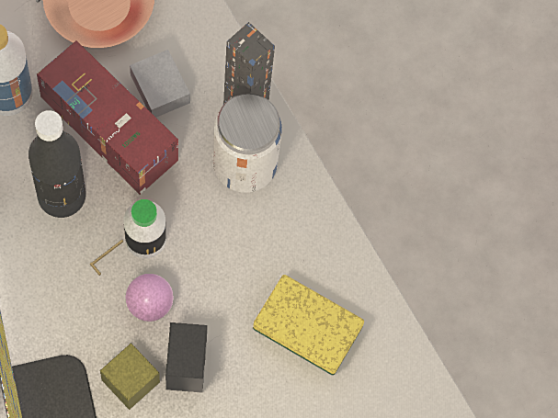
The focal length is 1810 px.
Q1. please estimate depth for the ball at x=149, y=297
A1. 2.12 metres.

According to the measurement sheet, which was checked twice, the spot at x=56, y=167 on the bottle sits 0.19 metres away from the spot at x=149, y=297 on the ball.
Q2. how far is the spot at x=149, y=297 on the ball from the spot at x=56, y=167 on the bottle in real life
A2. 0.19 metres.

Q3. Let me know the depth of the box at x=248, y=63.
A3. 2.07 metres.

